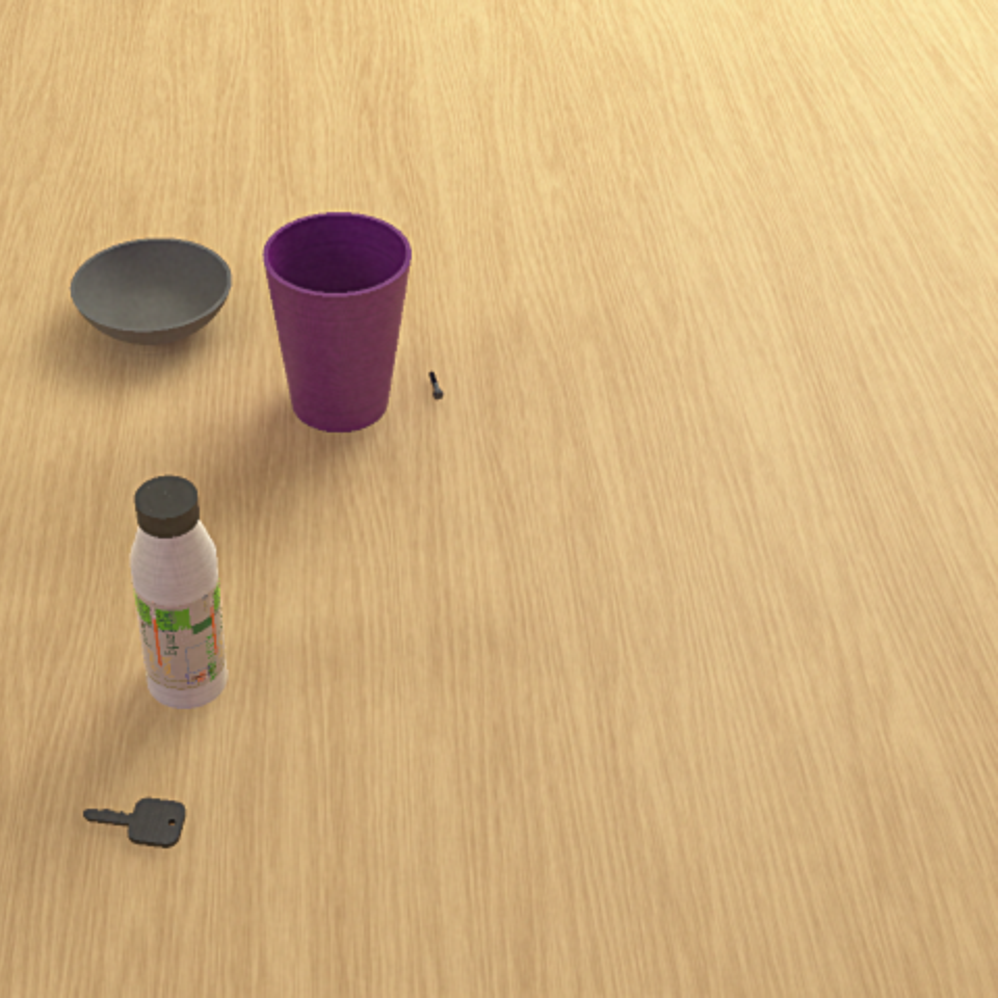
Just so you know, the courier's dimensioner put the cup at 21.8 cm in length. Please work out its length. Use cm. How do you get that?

Real span ≈ 21.8 cm (your figure)
So the length is 21.8 cm.
